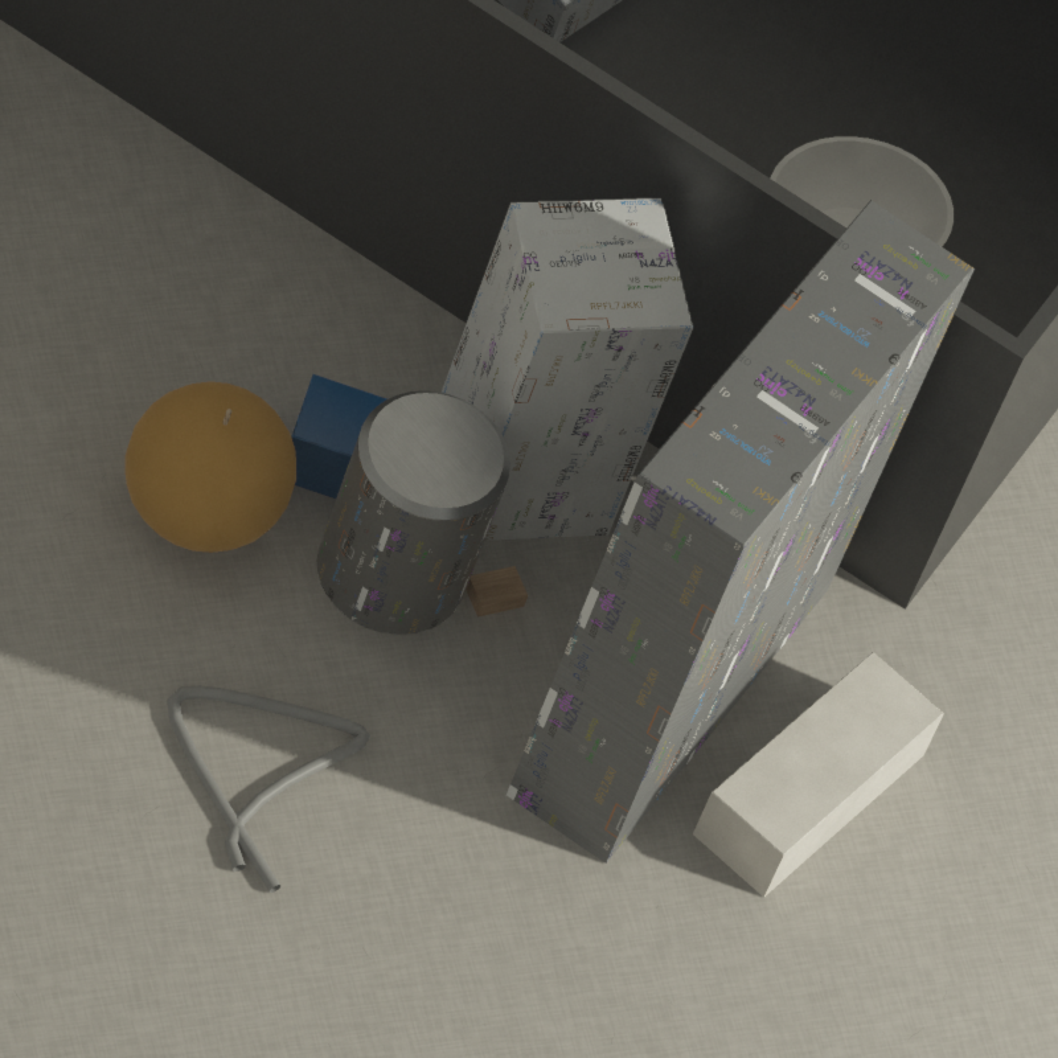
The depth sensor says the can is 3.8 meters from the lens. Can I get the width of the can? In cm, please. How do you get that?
Distance from the camera = 380.0 cm, as given
Opposite edges: (340, 487), (484, 538)
Size in the image = sqrt((484 - 340)**2 + (538 - 487)**2) = 153 px
Focal length ~ 7710 px
Real size = distance from the camera * size in the image / focal length = 380.0 * 153 / 7710 = 7.5 cm
